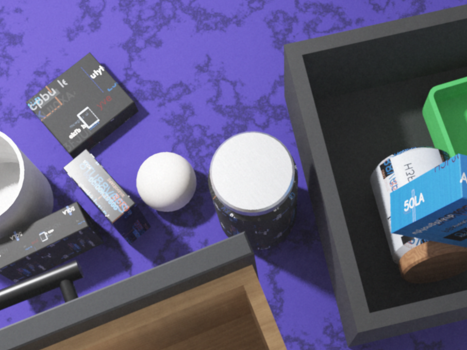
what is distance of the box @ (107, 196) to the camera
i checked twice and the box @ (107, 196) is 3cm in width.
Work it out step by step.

True span ≈ 3.0 cm (from the question)
Edges: (96, 206), (119, 186)
Span in pixels = sqrt((119 - 96)^2 + (206 - 186)^2) = 30 px
Focal length ≈ 880 px
Distance = focal length * true span / span in pixels = 880 * 3.0 / 30 = 88.0 cm
